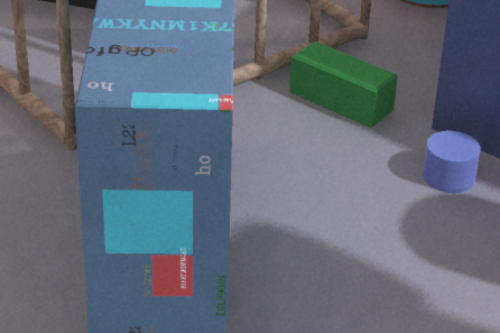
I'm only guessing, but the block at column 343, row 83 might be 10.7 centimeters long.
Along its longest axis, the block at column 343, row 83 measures 7 centimeters.
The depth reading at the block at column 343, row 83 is 75.4 centimeters.
